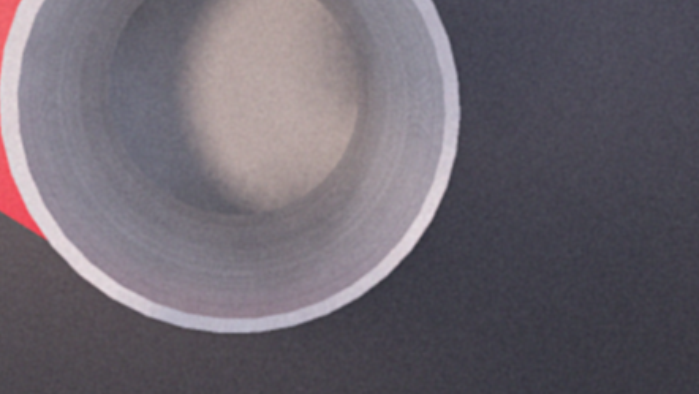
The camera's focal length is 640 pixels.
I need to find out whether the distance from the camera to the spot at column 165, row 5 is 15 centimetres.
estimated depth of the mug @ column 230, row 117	22 centimetres
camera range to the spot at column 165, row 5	21 centimetres
